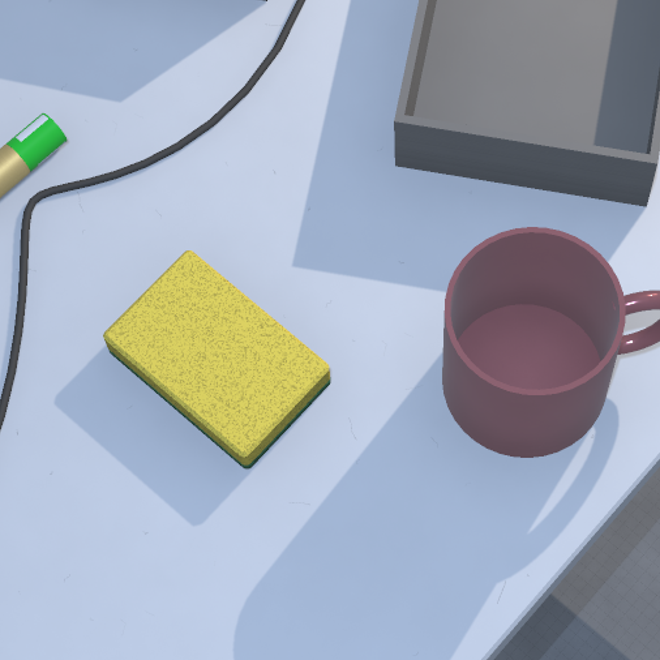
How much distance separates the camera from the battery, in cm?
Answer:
111.1
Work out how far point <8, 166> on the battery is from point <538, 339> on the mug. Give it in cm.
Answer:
31
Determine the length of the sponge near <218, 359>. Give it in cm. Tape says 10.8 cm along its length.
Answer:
10.8
